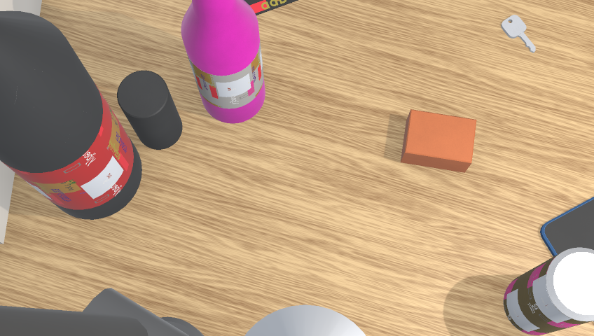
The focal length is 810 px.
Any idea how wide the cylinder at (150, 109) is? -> 1.6 in
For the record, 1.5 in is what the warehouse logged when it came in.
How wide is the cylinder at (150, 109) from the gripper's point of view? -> 1.5 in
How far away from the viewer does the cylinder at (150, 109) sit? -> 25 in
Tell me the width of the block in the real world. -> 2.3 in
